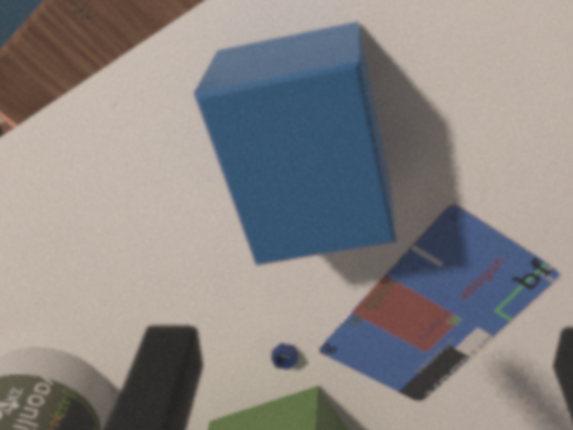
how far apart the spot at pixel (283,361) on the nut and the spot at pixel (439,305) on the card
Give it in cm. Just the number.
7
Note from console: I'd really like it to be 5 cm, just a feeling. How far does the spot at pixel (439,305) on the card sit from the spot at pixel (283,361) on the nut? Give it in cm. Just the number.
7
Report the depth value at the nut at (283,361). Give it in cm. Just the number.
26
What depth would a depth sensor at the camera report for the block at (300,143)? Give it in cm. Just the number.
17
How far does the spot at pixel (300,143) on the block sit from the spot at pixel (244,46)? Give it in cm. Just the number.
4
